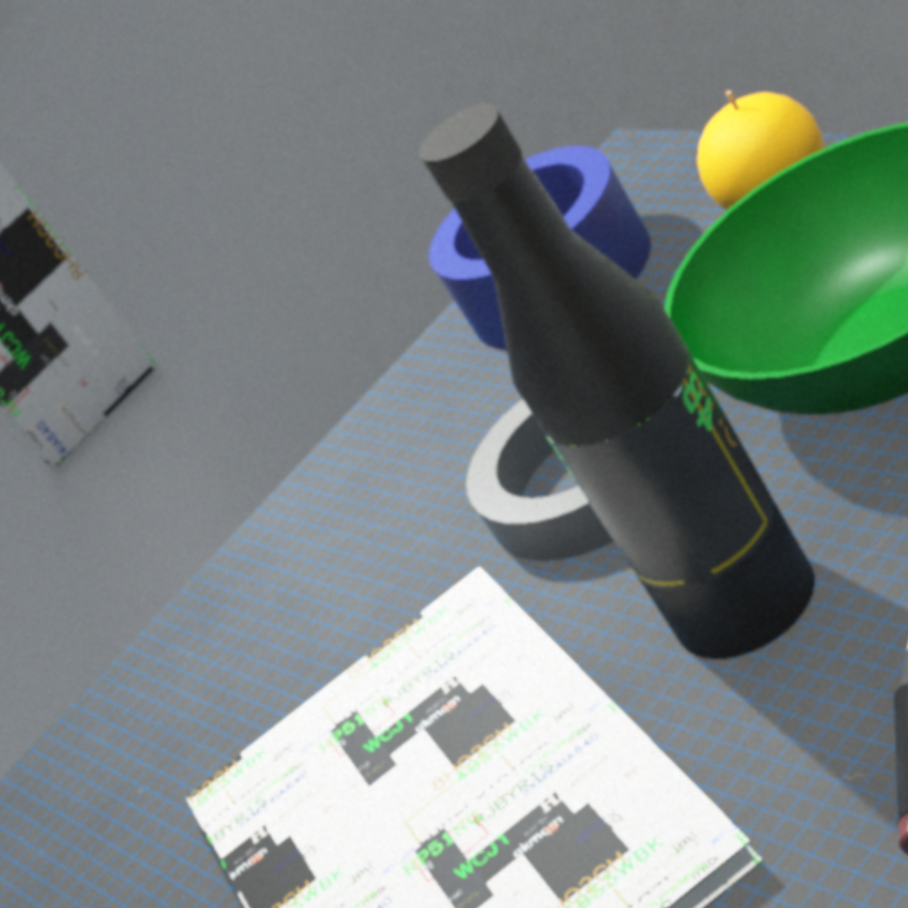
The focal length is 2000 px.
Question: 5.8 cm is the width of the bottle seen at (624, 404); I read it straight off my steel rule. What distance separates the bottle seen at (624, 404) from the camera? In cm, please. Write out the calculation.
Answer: True size ≈ 5.8 cm (from the question)
Edge pixels: (540, 423), (679, 336)
Size in pixels = √((679 − 540)² + (423 − 336)²) = 164 px
Distance from the camera = focal length × true size ÷ size in pixels = 2000 × 5.8 ÷ 164 = 70.7 cm
